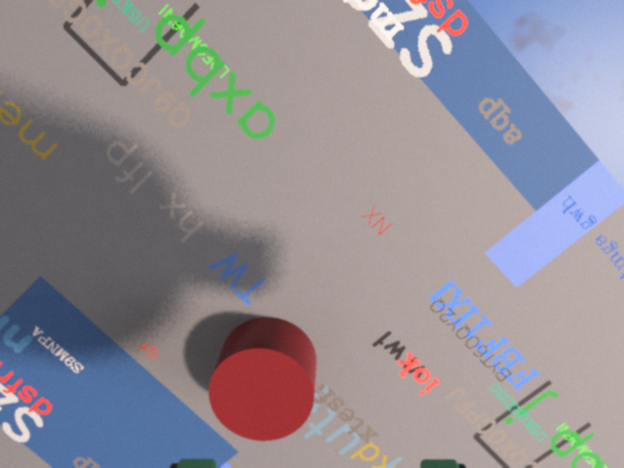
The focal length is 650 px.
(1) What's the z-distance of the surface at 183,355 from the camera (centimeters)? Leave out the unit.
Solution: 26.1
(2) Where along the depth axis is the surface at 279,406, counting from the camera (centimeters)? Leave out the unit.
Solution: 23.6
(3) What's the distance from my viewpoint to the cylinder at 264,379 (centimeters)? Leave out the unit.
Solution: 23.3
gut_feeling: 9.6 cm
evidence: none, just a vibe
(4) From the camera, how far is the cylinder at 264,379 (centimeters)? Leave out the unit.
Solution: 23.3
